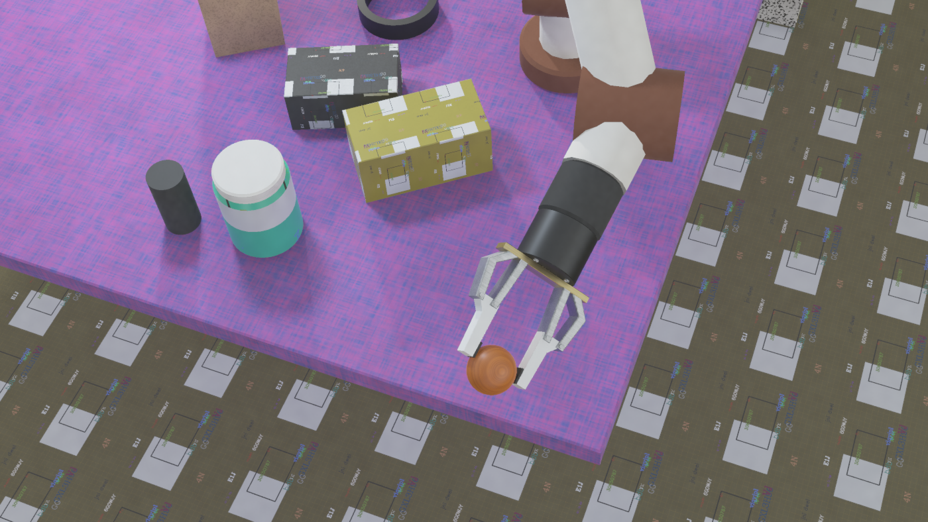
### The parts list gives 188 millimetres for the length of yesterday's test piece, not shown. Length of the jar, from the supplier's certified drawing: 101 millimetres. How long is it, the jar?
101 millimetres

